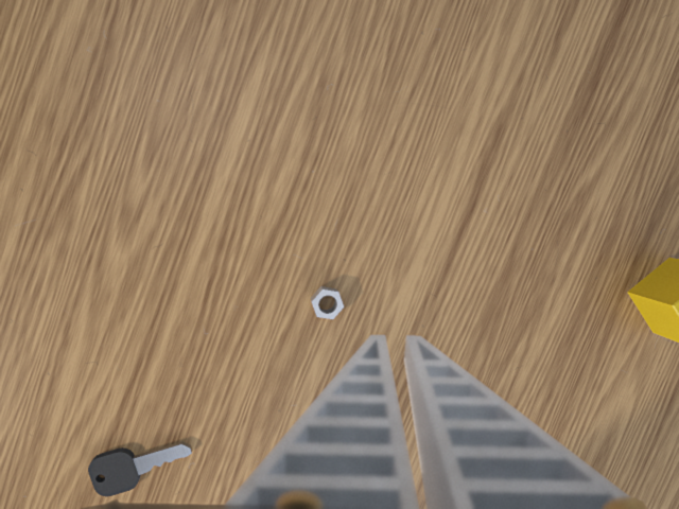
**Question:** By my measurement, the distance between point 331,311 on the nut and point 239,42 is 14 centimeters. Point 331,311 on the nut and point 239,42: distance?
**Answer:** 14 centimeters

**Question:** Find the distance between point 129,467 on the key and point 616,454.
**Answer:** roughly 28.7 centimeters

